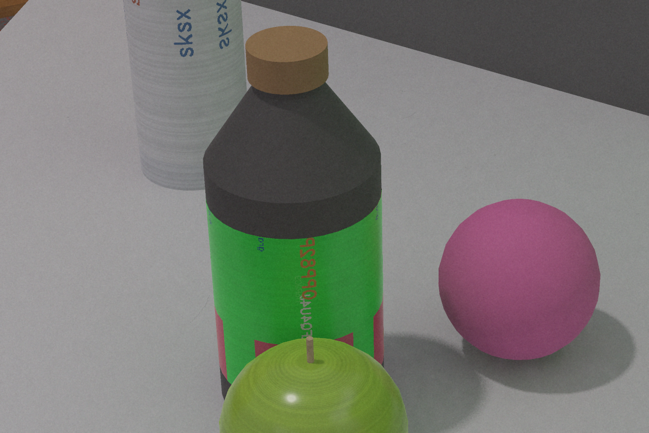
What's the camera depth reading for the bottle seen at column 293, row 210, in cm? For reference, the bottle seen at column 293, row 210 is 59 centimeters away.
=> 59 centimeters.
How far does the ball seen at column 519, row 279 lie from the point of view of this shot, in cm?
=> Approximately 64.2 centimeters.
